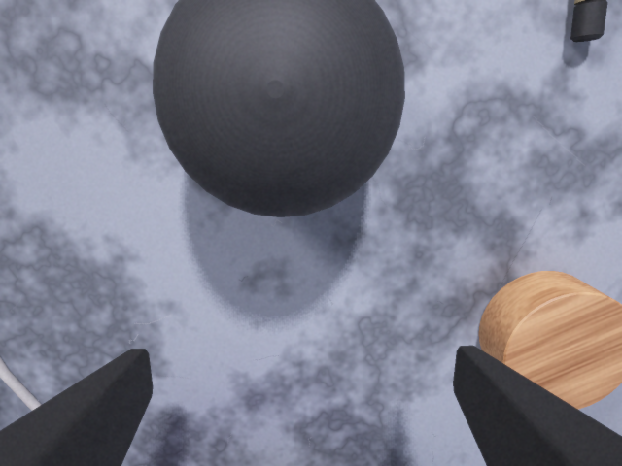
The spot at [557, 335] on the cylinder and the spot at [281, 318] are 10.4 cm apart.
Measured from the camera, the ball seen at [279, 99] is 8 cm away.
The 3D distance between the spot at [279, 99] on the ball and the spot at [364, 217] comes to 8.4 cm.
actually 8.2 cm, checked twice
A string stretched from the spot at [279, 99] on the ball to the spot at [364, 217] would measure 8.2 cm.
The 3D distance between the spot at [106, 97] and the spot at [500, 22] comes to 13.6 cm.
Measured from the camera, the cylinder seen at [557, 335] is 14.5 cm away.
